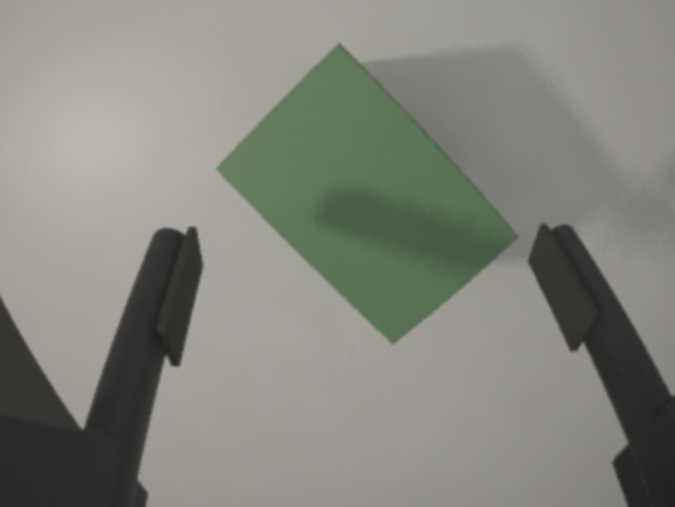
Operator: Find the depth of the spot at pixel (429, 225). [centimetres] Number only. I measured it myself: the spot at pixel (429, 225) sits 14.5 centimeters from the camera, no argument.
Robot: 14.5
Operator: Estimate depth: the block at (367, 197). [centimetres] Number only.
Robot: 14.4
